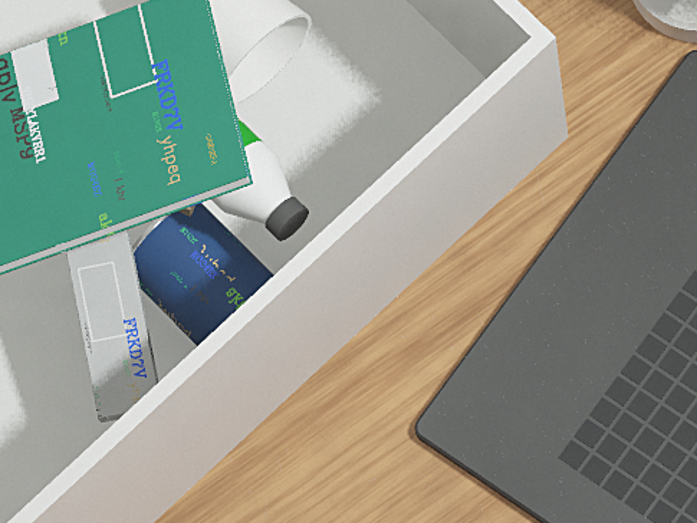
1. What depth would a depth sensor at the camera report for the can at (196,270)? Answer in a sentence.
It's roughly 13.3 ft from the lens.
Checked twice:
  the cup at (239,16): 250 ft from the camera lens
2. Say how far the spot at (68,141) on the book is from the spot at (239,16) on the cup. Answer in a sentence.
They're about 0.6 ft apart.
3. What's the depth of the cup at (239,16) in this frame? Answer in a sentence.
About 13.4 ft, going by the photo. Is 250 ft a typo?
